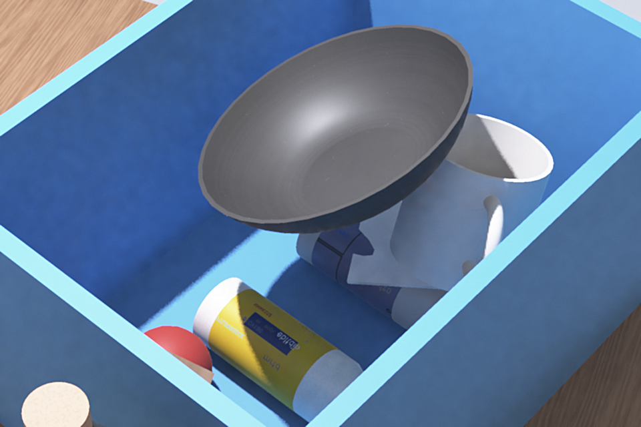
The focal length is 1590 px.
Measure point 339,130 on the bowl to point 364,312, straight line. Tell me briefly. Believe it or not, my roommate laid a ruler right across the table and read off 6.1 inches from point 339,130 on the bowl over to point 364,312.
6.1 inches
